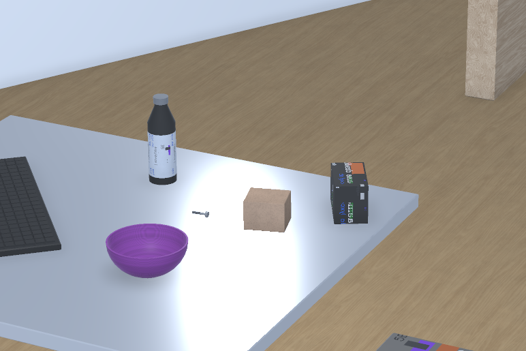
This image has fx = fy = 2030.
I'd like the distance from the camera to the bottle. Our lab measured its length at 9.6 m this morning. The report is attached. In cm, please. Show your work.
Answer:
9.6 m can't be right, so I'll go by the picture.
Physical size: about 18.7 cm
Endpoints: (160, 93), (163, 184)
Size in pixels = sqrt((163 - 160)^2 + (184 - 93)^2) = 91 px
Distance from the camera = focal length * physical size / size in pixels = 2030 * 18.7 / 91 = 417.2 cm
